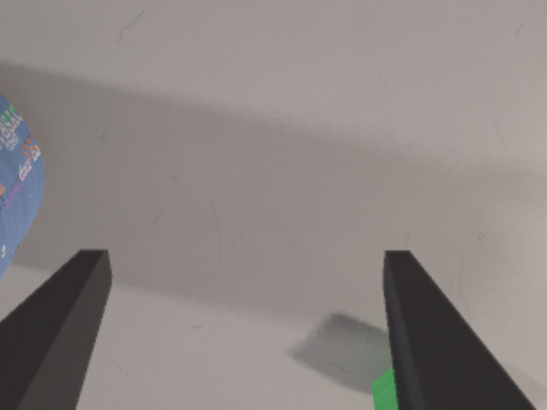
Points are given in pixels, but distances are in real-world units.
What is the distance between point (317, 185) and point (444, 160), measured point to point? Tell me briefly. Somewhere around 4.2cm.
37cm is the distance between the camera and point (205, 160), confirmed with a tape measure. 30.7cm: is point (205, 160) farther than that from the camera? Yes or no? Yes.
